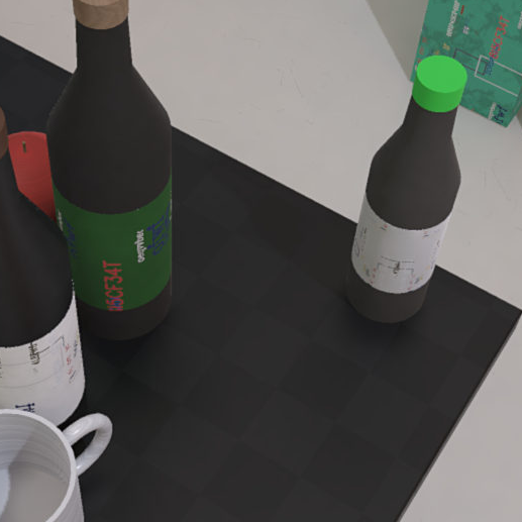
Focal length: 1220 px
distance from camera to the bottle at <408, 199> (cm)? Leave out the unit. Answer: 77.8
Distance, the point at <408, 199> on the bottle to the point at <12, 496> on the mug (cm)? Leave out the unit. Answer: 32.2
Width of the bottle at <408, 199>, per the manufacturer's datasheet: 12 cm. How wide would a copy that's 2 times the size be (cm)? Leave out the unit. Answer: 24
